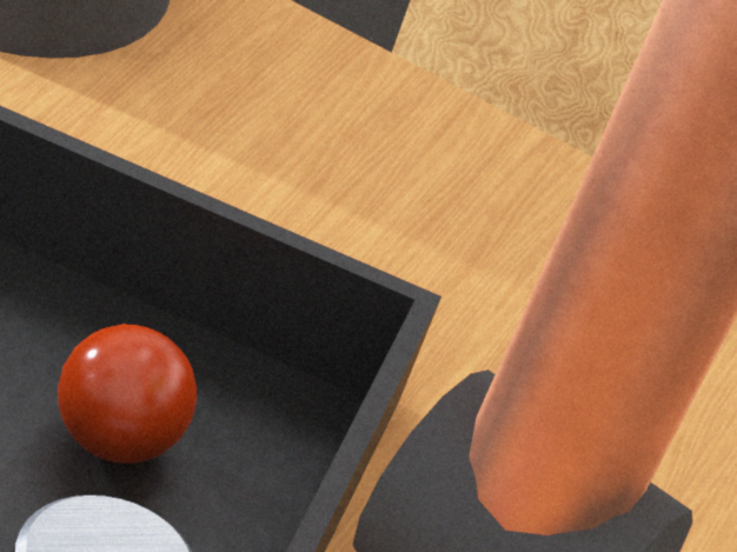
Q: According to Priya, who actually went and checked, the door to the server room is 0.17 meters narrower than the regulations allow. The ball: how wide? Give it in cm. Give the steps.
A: Distance from the camera ~ 124.9 cm
Edge pixels: (58, 394), (196, 394)
Size in the image = 196 - 58 = 138 px
Focal length ~ 2630 px
Physical size = distance from the camera * size in the image / focal length = 124.9 * 138 / 2630 = 6.6 cm
